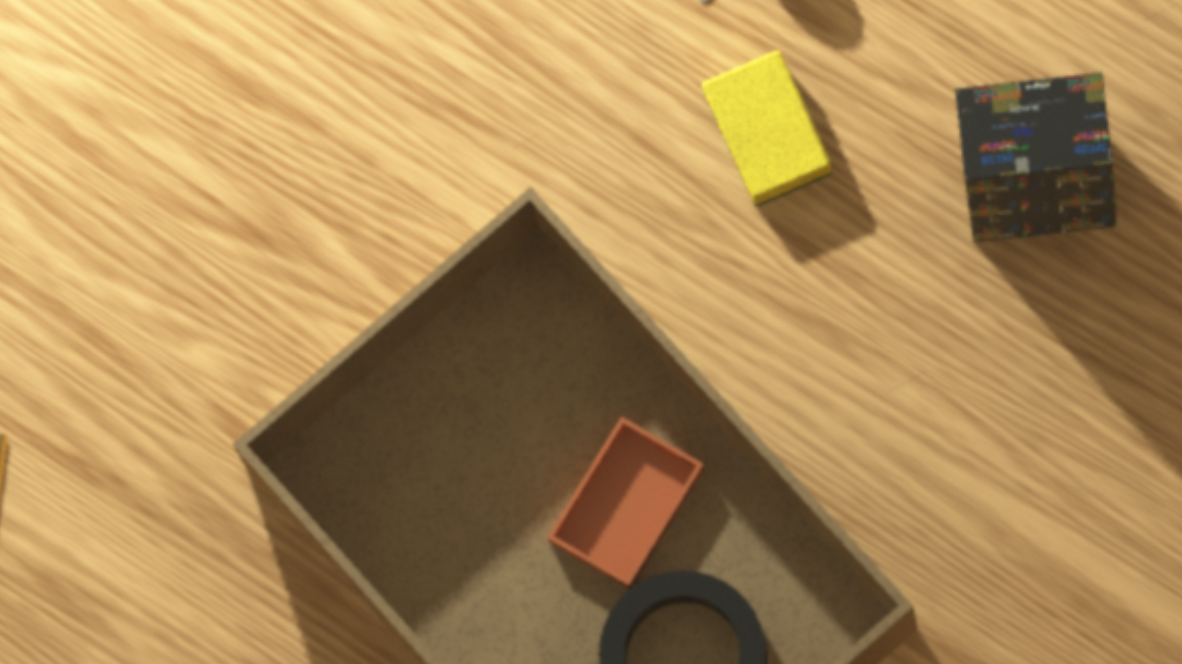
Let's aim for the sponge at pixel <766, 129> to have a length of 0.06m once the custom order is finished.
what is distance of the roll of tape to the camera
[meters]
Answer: In camera coordinates, the roll of tape has a depth of 5.13m.
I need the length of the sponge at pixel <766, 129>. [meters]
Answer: The true length of the sponge at pixel <766, 129>, not its pixel size, is 0.09m.
